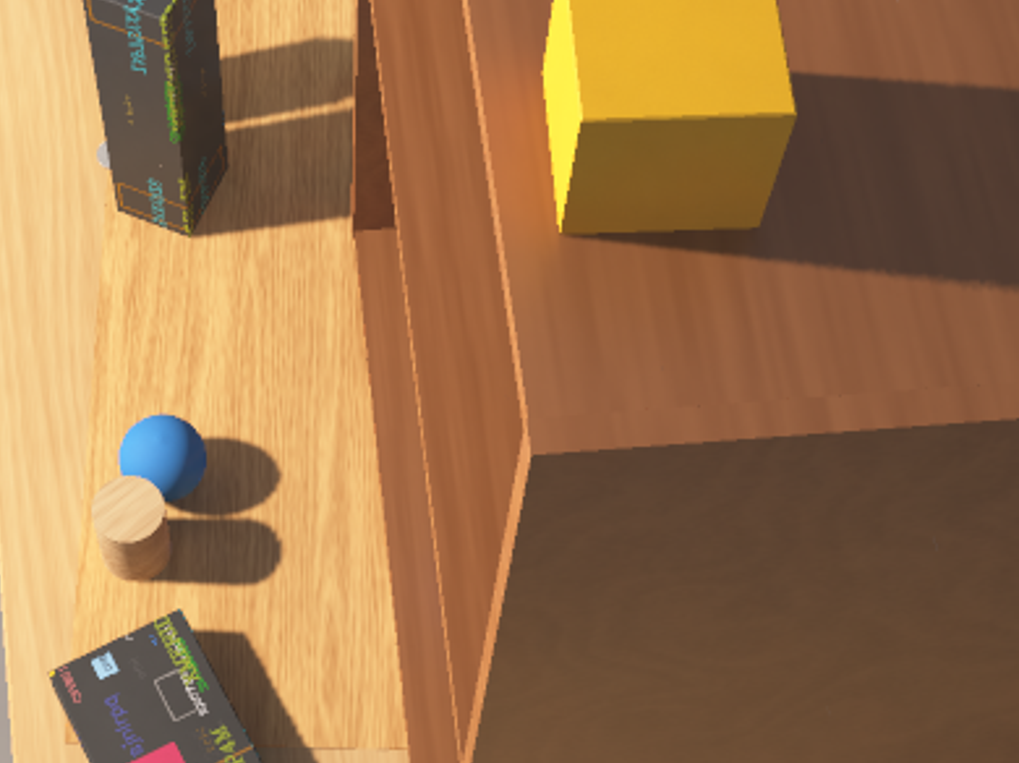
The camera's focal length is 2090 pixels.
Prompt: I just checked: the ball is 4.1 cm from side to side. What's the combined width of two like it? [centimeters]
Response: 8.2 cm

